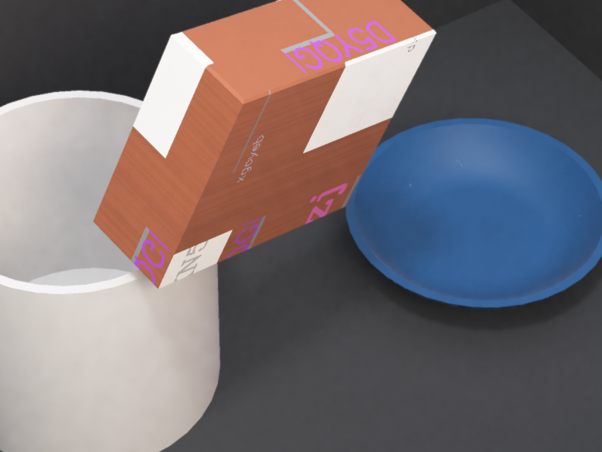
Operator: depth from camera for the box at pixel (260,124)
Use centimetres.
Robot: about 56.5cm
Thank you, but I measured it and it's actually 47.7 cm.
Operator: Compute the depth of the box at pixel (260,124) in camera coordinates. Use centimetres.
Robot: 47.7cm
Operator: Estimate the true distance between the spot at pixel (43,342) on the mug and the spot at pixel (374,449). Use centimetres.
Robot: about 9.8cm
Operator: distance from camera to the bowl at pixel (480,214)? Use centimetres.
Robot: about 62.2cm
